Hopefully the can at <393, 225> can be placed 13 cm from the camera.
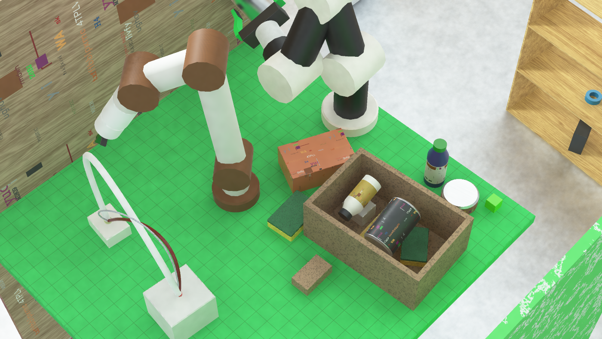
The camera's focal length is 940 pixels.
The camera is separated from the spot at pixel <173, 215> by 212 cm.
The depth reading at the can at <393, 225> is 194 cm.
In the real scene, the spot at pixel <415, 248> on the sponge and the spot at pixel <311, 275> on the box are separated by 23 cm, point to point.
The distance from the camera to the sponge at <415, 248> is 202 cm.
